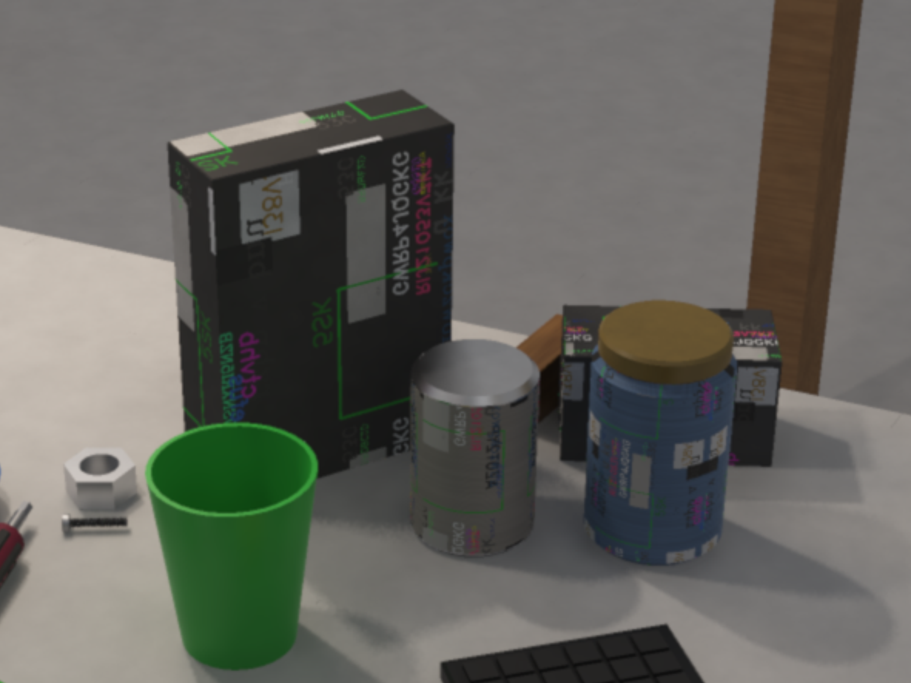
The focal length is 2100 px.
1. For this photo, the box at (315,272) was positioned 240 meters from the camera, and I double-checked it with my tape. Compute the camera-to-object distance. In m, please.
240 meters can't be right. It looks like about 1.23 meters.
